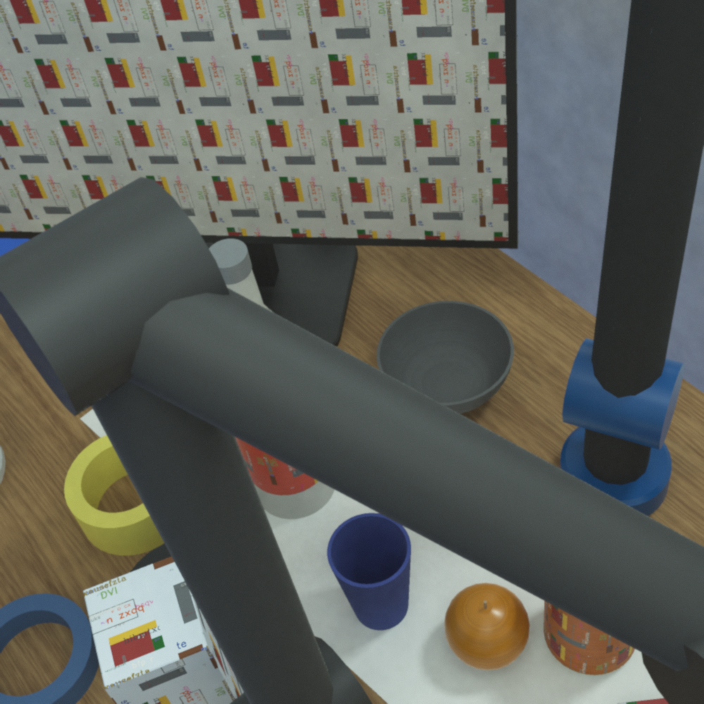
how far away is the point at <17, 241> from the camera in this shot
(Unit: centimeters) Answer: roughly 224.3 centimeters
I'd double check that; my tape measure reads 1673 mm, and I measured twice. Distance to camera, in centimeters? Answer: 167.3 centimeters
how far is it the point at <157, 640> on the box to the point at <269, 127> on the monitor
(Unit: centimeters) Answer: roughly 35.9 centimeters
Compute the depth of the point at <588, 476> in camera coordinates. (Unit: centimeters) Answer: roughly 68 centimeters
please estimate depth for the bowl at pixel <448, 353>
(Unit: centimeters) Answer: roughly 78.9 centimeters
